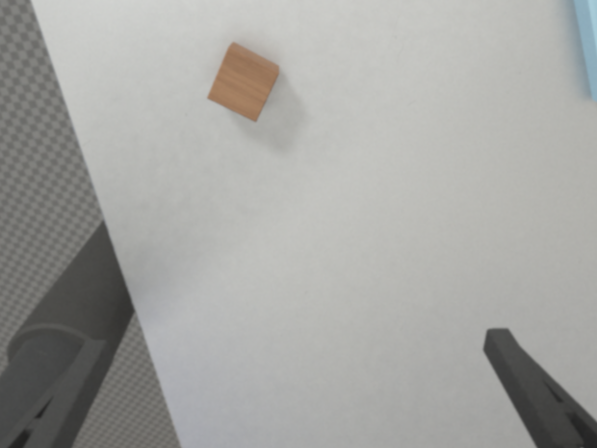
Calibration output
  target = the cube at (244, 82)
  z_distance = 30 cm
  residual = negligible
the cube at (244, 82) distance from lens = 30 cm
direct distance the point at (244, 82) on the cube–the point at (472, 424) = 44 cm
